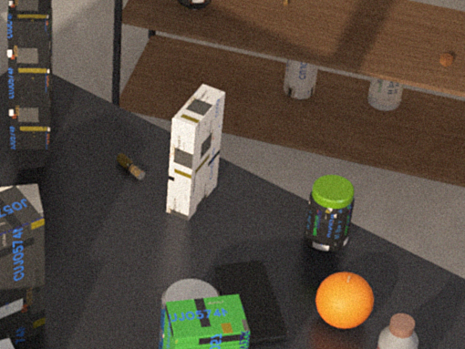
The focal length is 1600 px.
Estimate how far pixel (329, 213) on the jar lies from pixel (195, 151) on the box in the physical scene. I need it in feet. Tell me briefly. Around 0.6 feet, point to point.
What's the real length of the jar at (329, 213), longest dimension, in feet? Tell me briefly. 0.3 feet end to end.
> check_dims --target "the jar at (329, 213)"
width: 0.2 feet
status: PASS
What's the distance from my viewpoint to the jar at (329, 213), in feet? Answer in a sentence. The depth is 7.2 feet.
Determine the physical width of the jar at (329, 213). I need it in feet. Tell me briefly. From what you told me, 0.2 feet.
